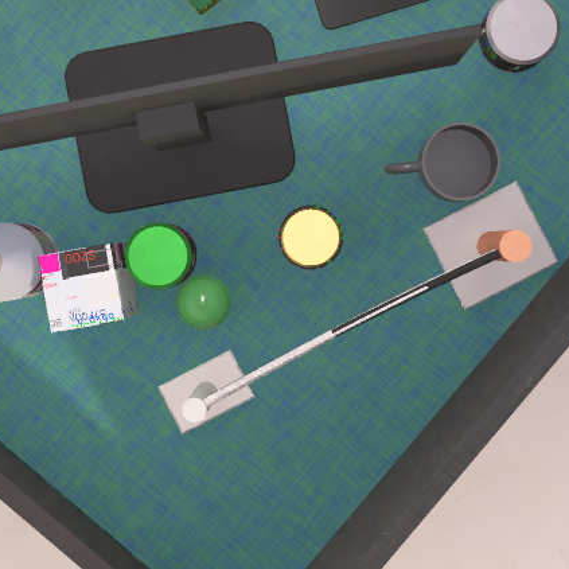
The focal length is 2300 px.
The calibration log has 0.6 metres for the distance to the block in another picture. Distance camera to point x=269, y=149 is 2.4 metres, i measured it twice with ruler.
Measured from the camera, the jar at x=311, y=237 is 2.3 metres away.
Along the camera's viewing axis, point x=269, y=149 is 2.4 metres out.
